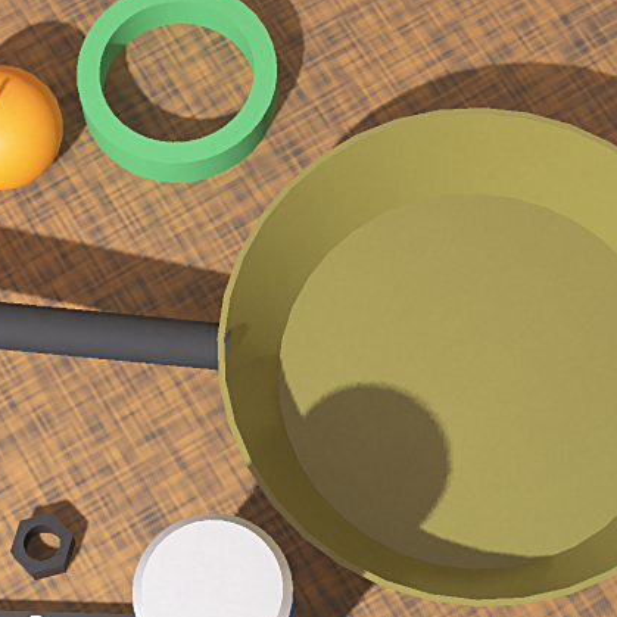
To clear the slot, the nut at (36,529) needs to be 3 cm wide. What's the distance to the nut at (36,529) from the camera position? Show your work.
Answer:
Actual size ≈ 2.9 cm
Edges: (11, 554), (73, 539)
Size in the image = sqrt((73 - 11)^2 + (554 - 539)^2) = 64 px
Focal length ≈ 2470 px
Distance from the camera = focal length * actual size / size in the image = 2470 * 2.9 / 64 = 111.9 cm
